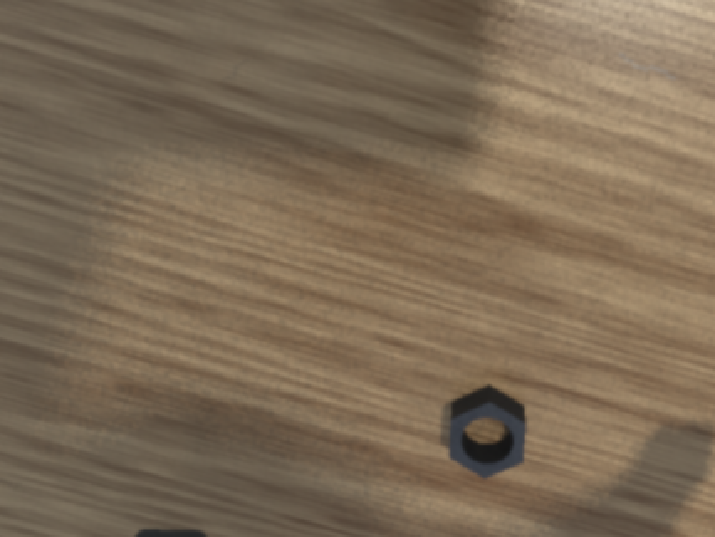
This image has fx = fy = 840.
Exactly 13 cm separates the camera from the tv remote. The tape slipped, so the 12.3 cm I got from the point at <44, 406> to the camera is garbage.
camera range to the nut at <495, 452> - 14.8 cm
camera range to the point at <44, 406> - 16.1 cm
